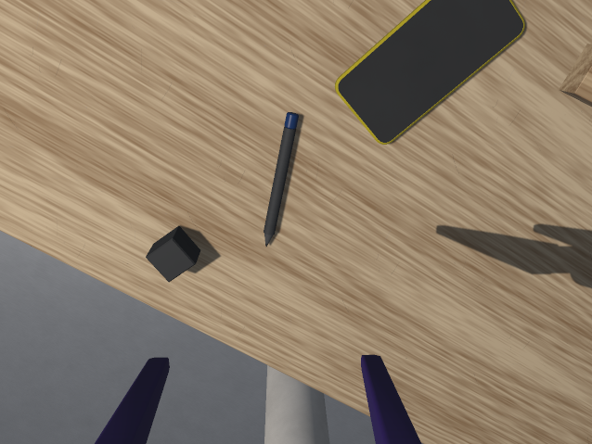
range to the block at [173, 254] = 41.4 cm.
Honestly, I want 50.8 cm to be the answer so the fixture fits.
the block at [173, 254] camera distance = 41.4 cm.
